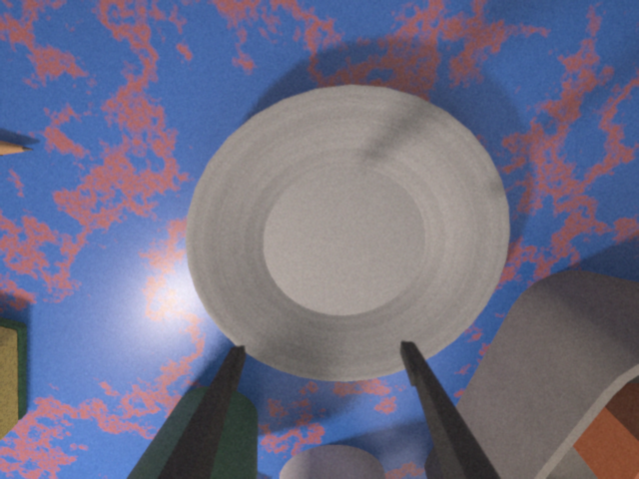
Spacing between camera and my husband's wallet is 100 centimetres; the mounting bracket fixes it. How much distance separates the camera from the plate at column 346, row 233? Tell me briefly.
Roughly 17.2 centimetres.
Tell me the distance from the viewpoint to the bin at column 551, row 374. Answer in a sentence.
It's roughly 16.1 centimetres from the lens.
